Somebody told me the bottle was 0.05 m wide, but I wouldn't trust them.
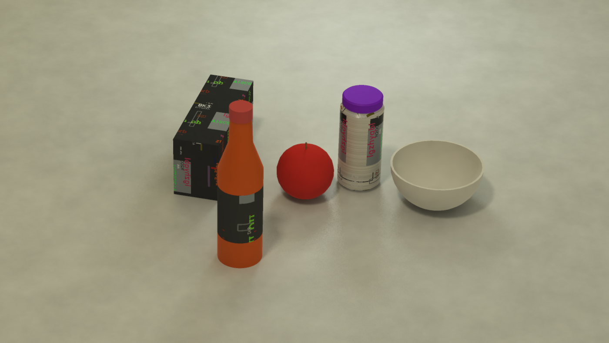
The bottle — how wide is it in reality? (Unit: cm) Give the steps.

Depth ≈ 233.4 cm
Endpoints: (217, 184), (263, 184)
Apparent span = 263 - 217 = 46 px
Focal length ≈ 1810 px
Actual span = depth * apparent span / focal length = 233.4 * 46 / 1810 = 5.9 cm
